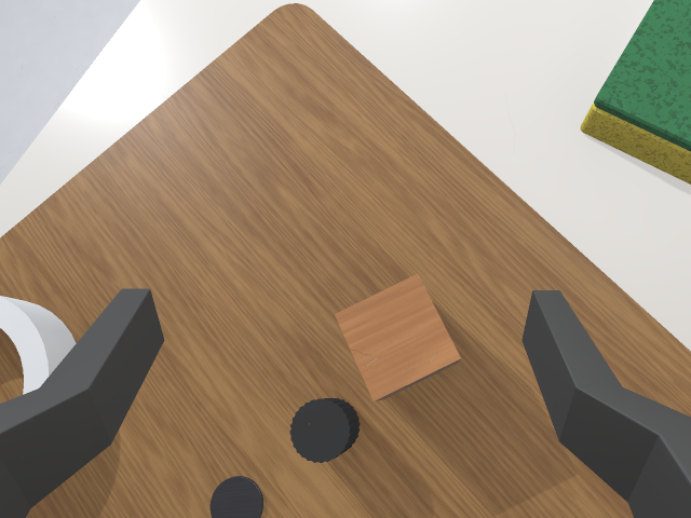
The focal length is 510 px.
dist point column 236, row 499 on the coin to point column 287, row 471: 26 mm
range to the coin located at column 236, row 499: 242 mm
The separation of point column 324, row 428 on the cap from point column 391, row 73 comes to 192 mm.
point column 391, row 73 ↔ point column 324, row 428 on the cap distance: 192 mm
